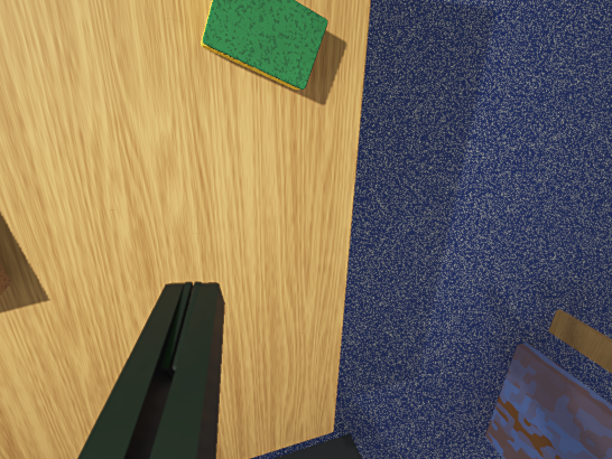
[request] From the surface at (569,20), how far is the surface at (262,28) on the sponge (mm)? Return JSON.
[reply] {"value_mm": 1645}
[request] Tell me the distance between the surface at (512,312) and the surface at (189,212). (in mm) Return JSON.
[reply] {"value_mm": 2145}
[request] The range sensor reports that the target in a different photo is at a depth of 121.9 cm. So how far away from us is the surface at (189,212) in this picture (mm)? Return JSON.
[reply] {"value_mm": 339}
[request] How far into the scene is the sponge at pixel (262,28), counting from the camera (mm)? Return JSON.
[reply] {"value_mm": 276}
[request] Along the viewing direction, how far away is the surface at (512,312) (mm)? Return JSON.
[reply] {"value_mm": 1941}
